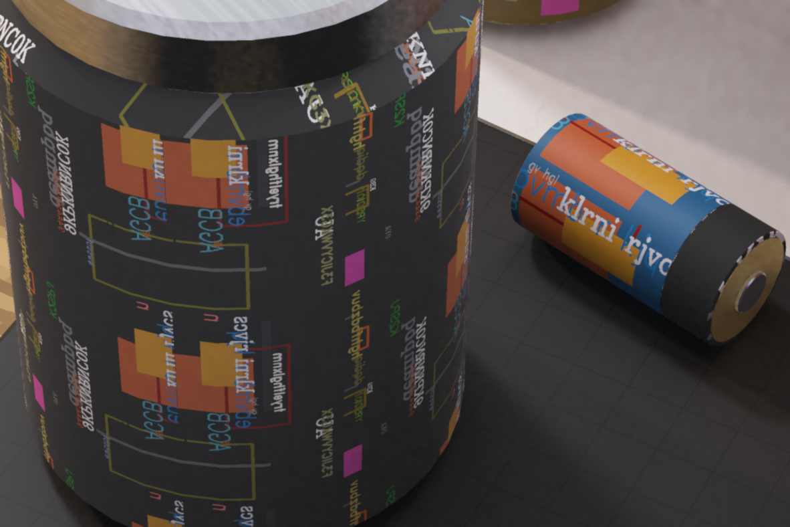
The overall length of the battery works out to 0.055 m.
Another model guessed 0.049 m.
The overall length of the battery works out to 0.055 m.
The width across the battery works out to 0.026 m.
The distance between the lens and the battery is 0.572 m.
